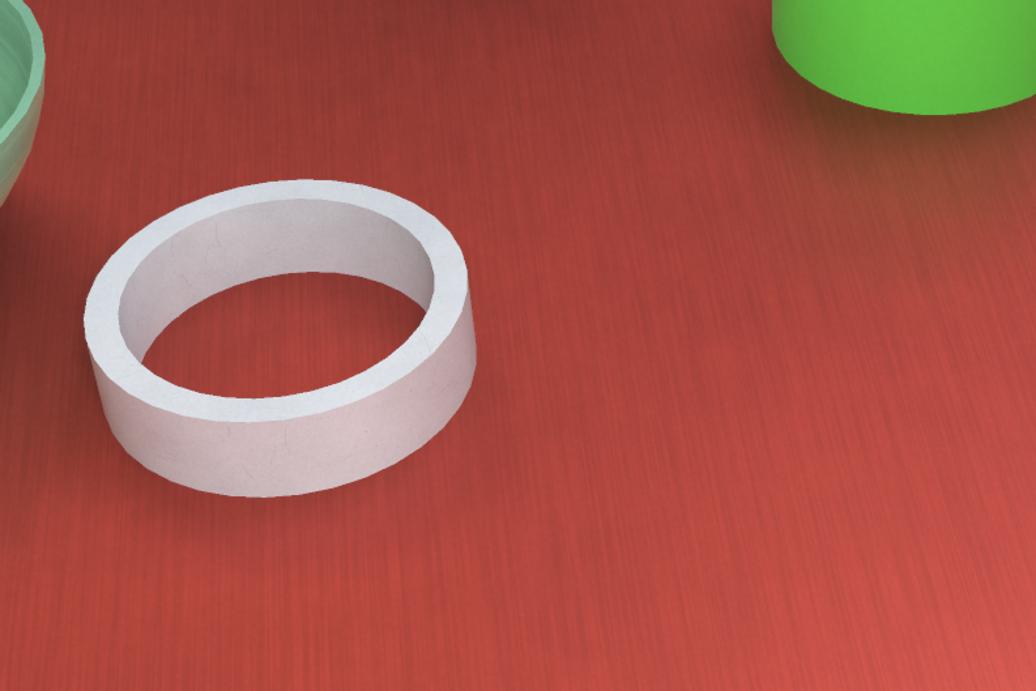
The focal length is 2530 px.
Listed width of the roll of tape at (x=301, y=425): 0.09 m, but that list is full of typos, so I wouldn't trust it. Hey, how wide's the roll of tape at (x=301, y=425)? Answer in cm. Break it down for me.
Depth ≈ 60.1 cm
Edge pixels: (96, 375), (470, 300)
Span in the image = √((470 − 96)² + (375 − 300)²) = 381 px
Real span = depth × span in the image ÷ focal length = 60.1 × 381 ÷ 2530 = 9.1 cm
